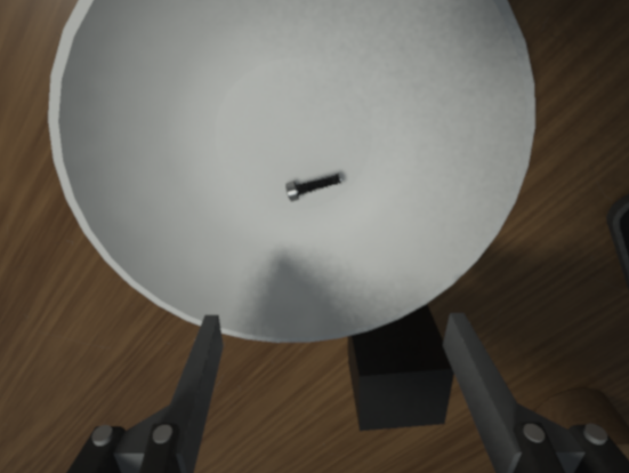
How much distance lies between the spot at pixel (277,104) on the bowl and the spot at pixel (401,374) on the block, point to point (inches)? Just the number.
5.5
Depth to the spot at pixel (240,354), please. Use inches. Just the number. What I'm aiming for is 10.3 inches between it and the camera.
10.1
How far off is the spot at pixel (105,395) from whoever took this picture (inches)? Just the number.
10.7
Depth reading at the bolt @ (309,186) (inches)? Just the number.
7.2
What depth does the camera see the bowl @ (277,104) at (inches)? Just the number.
6.6
